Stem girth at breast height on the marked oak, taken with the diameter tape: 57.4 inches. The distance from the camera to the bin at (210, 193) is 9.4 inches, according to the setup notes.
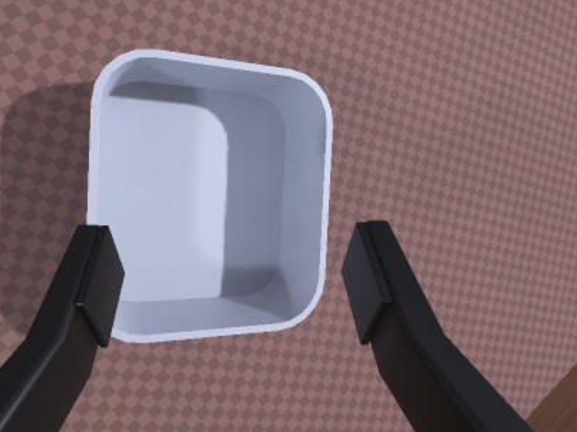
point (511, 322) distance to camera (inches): 15.2
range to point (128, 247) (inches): 8.6
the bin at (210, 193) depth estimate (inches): 9.4
